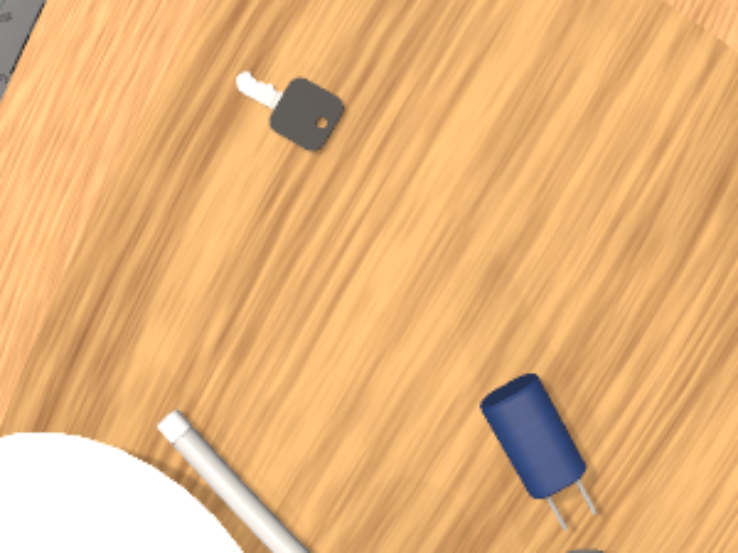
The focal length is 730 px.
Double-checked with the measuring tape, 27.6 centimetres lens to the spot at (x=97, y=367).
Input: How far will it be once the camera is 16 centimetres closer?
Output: 11.6 centimetres
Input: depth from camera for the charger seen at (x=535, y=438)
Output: 24.8 centimetres
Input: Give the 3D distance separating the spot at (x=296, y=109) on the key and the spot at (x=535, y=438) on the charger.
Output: 14.5 centimetres
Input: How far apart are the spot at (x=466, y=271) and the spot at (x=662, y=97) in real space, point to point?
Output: 10 centimetres
